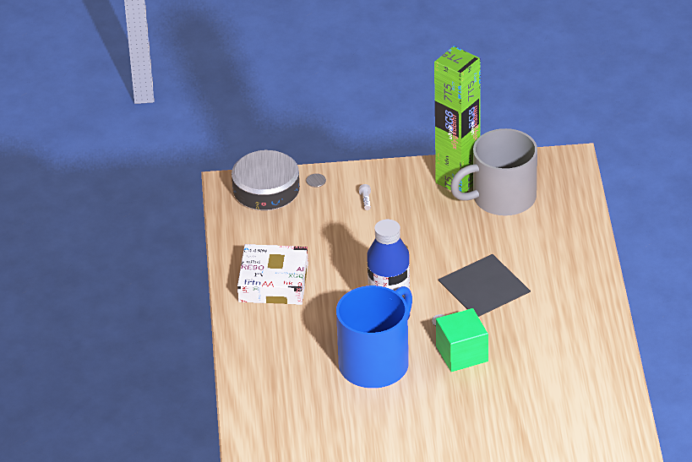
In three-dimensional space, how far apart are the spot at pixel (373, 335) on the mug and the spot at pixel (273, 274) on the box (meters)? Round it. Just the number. 0.2
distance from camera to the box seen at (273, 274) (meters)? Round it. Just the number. 3.6
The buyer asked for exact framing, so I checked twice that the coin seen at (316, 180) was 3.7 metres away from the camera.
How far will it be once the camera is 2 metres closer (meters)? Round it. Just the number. 1.7
